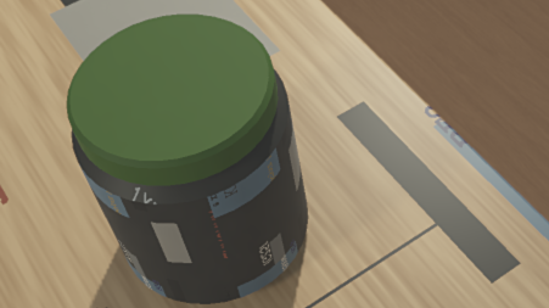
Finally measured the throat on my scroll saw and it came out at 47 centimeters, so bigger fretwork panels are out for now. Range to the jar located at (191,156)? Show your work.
Actual size: about 8.5 cm
Edge pixels: (100, 204), (289, 110)
Size in pixels = sqrt((289 - 100)^2 + (204 - 110)^2) = 211 px
Focal length: about 900 px
Distance = focal length * actual size / size in pixels = 900 * 8.5 / 211 = 36.3 cm
